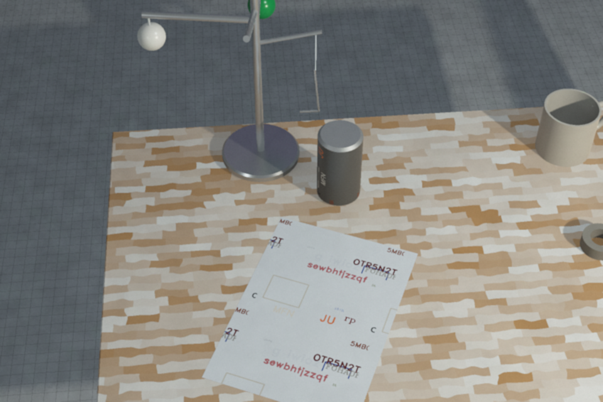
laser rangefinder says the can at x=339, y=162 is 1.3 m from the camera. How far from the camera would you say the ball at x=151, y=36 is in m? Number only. 1.26
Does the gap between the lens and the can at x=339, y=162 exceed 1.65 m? Nope.
